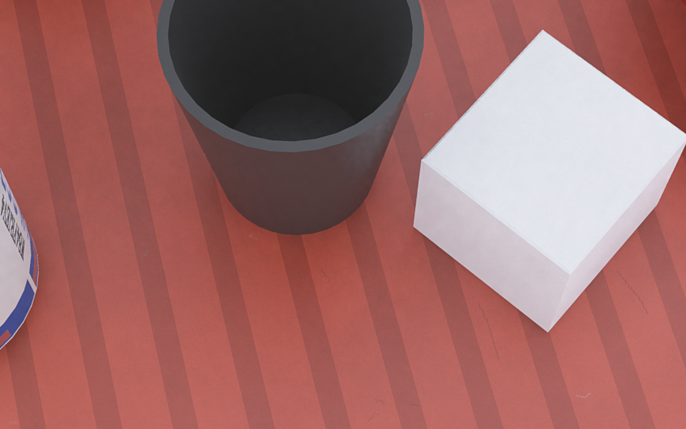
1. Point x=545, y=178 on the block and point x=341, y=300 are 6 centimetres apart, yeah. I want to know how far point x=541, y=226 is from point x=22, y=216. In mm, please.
116
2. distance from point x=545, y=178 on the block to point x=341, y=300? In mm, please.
60
